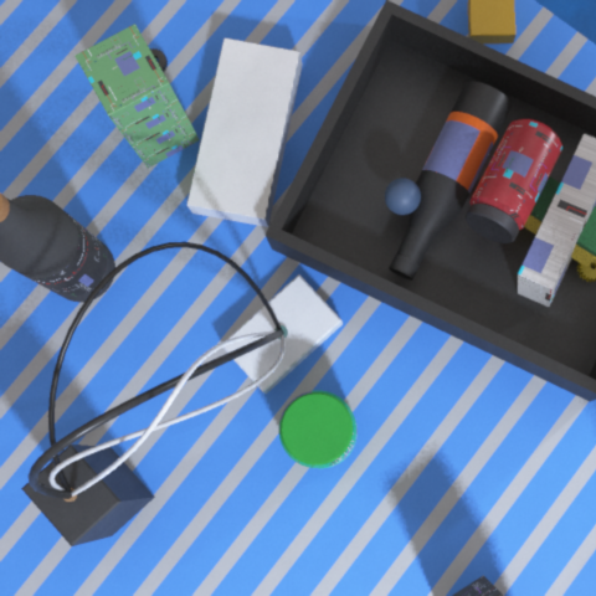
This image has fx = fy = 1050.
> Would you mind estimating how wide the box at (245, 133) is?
Approx. 92 millimeters
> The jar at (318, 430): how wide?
Approx. 78 millimeters
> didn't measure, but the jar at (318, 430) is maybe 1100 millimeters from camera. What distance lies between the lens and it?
Approx. 1068 millimeters
